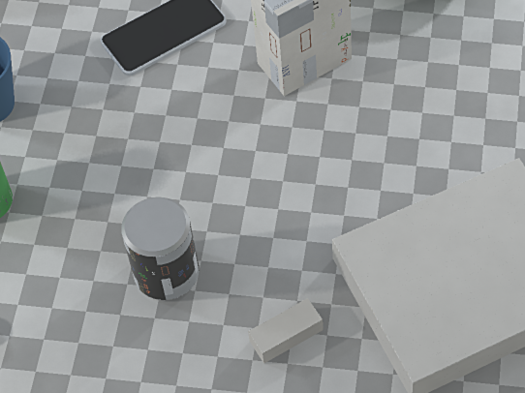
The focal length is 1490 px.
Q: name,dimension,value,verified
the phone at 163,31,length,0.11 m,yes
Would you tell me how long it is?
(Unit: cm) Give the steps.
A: True span = 11.0 cm (from the question)
Answer: 11.0 cm
